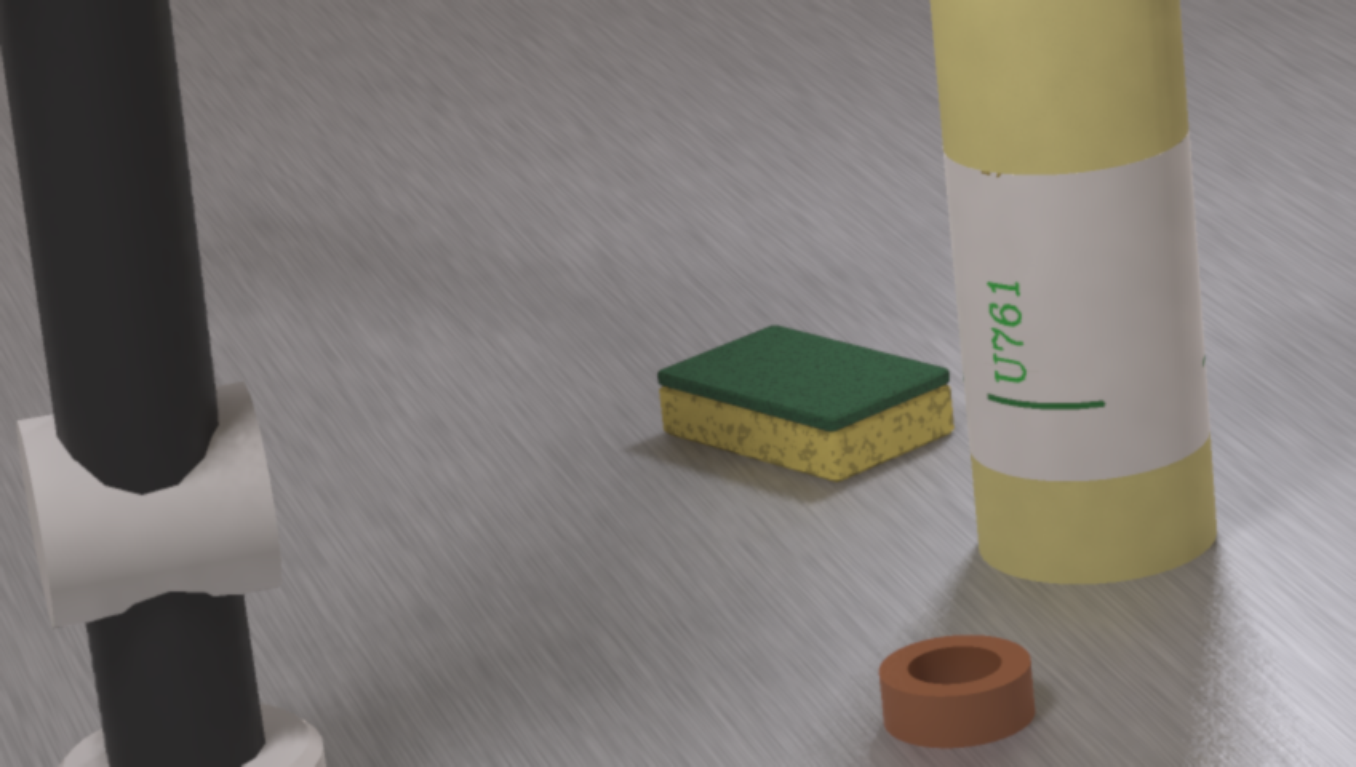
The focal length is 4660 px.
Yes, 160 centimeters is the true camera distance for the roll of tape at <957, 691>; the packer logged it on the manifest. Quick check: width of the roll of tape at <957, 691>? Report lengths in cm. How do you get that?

Depth = 160.0 cm (given)
Opposite edges: (881, 697), (1032, 685)
Apparent size = √((1032 − 881)² + (697 − 685)²) = 151 px
Physical size = depth × apparent size / focal length = 160.0 × 151 / 4660 = 5.2 cm
